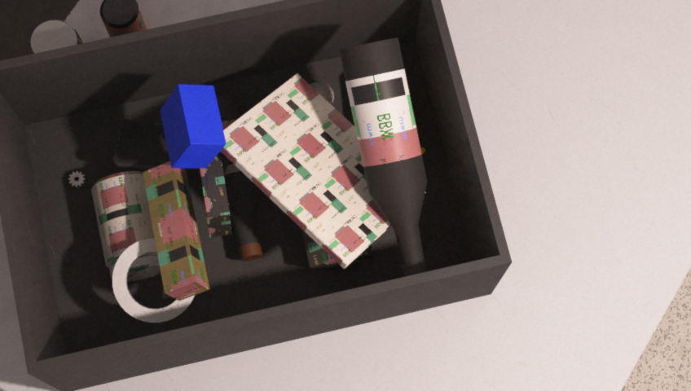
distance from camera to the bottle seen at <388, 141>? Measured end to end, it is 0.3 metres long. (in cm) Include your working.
Real span = 30.0 cm (given)
Edges: (368, 43), (415, 273)
Apparent span = √((415 - 368)² + (273 - 43)²) = 235 px
Focal length ≈ 1300 px
Distance from the camera = focal length × real span / apparent span = 1300 × 30.0 / 235 = 166.0 cm
